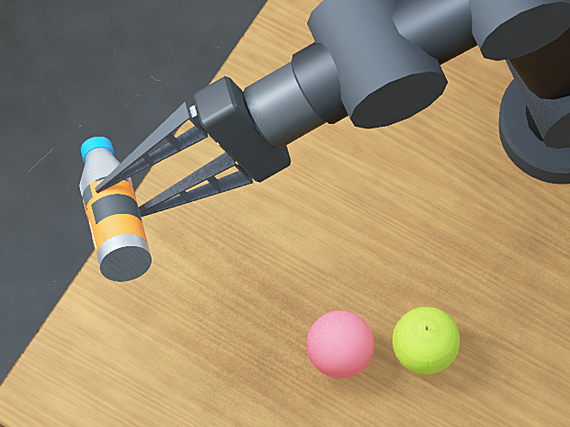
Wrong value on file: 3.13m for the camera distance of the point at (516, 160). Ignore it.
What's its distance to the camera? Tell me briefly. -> Looks like 3.74m.
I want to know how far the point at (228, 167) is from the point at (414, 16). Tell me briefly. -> About 0.24m, straight-line.
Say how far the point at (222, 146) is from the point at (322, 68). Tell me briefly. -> It's about 0.12m.
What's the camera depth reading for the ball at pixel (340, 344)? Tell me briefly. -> Roughly 3.62m.
